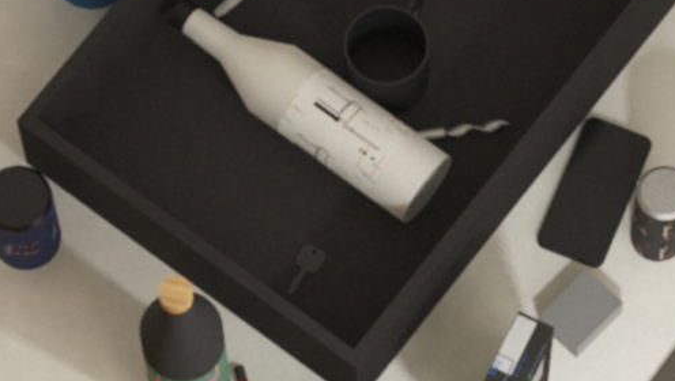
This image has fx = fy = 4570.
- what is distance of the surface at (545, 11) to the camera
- 443 centimeters.
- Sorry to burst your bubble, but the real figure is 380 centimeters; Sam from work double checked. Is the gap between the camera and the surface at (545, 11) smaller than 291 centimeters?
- No.
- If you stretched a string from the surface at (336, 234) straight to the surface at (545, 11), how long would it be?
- 26 centimeters.
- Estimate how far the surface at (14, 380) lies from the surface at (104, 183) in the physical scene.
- 19 centimeters.
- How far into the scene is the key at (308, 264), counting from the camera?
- 373 centimeters.
